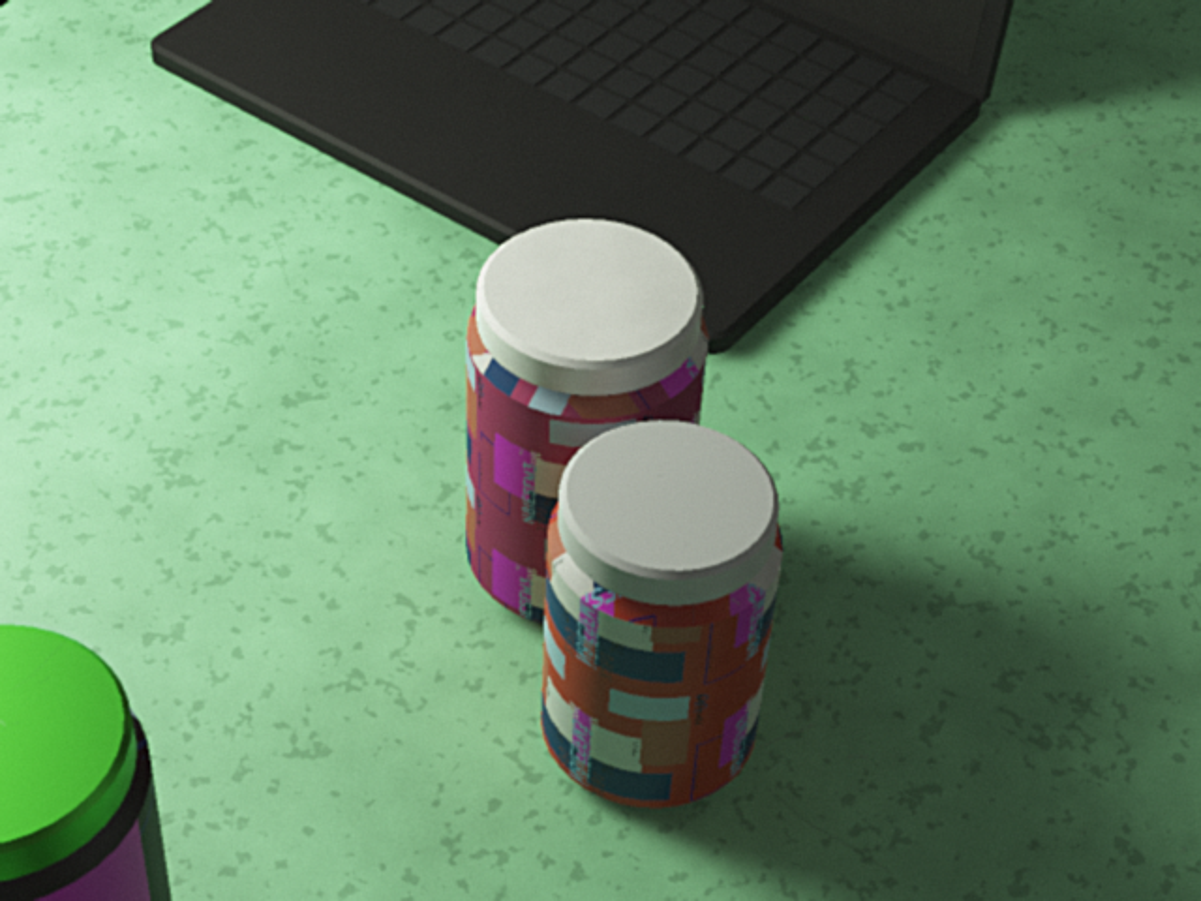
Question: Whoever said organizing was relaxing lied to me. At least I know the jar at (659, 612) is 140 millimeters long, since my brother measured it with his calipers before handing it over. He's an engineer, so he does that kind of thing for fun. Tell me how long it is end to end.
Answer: 140 millimeters

